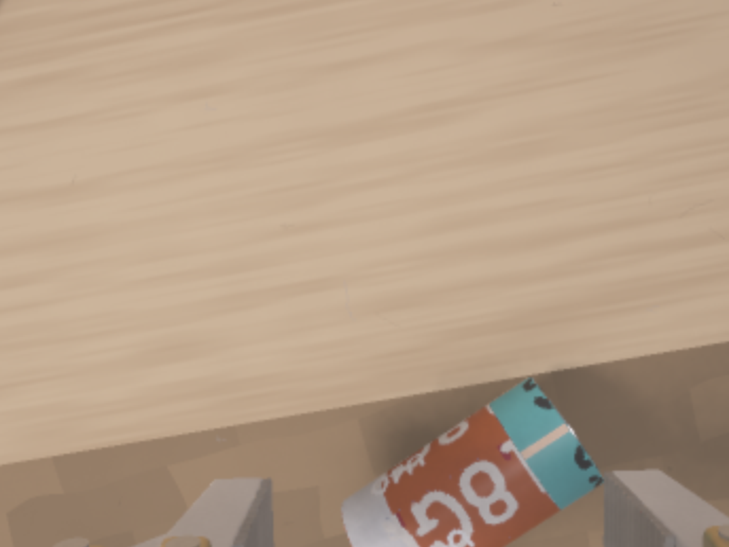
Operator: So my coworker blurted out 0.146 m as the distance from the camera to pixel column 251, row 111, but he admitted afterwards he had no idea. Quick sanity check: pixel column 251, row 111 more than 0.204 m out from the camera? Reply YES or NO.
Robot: NO
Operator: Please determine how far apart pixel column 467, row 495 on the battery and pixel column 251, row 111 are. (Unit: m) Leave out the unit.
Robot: 0.096
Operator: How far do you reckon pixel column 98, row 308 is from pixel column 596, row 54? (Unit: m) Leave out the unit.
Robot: 0.128
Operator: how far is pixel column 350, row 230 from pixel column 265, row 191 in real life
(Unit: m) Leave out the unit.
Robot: 0.021
